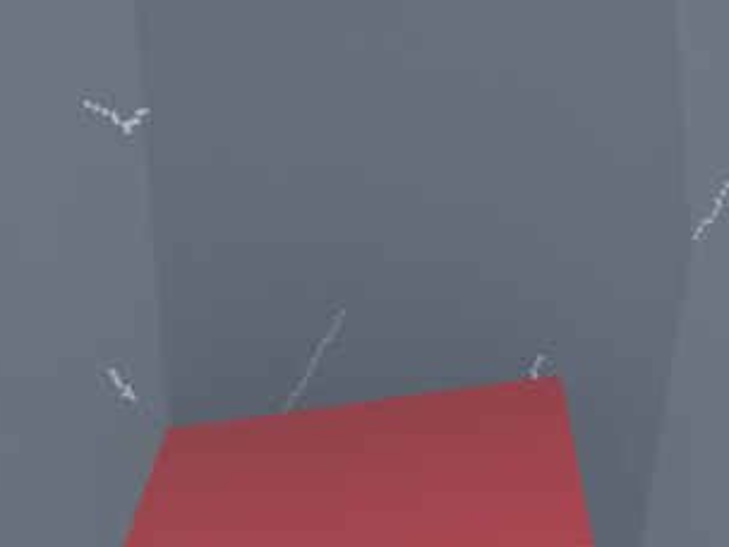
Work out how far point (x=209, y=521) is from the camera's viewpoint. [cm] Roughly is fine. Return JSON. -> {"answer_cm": 12}
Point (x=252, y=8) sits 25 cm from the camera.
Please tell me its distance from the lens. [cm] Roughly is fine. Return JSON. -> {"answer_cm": 25}
